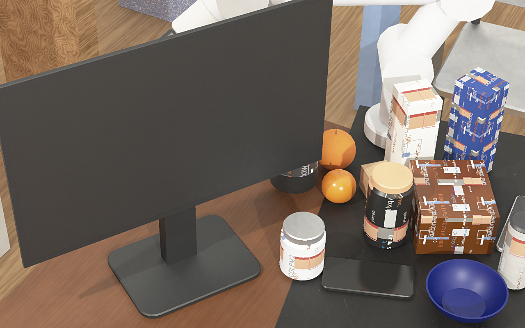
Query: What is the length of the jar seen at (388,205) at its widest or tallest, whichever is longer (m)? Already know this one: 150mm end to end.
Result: 0.15
